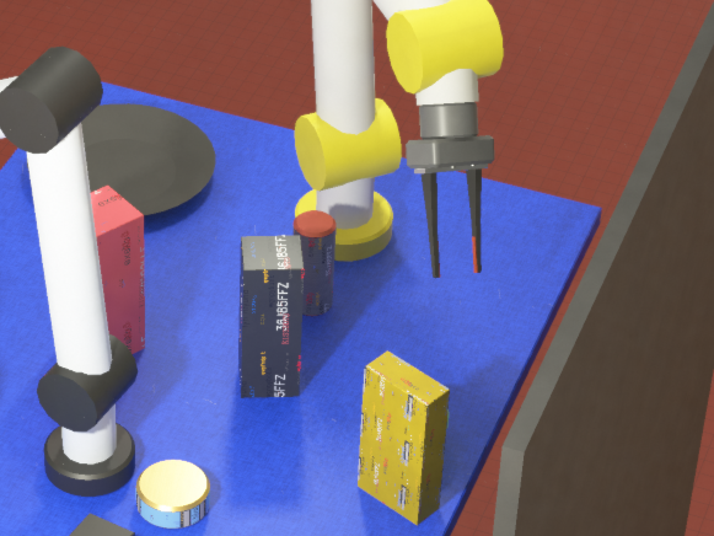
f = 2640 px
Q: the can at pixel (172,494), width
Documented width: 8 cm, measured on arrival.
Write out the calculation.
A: Real size ~ 8.0 cm (your figure)
There's nothing to calculate: the width is 8.0 cm.
